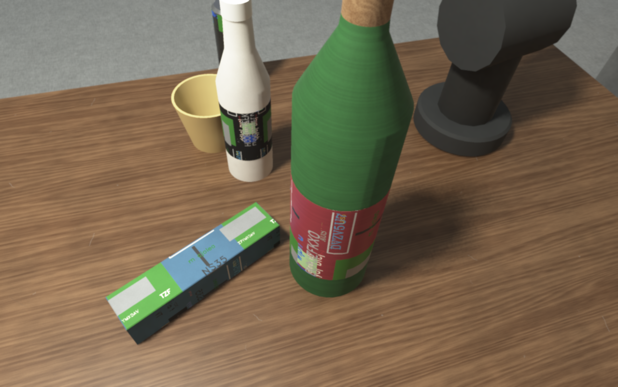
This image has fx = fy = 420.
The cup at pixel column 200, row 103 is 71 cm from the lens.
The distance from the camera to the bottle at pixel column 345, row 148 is 33.6 cm.
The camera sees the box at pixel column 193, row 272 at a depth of 50.6 cm.
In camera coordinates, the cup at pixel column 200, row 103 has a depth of 71 cm.
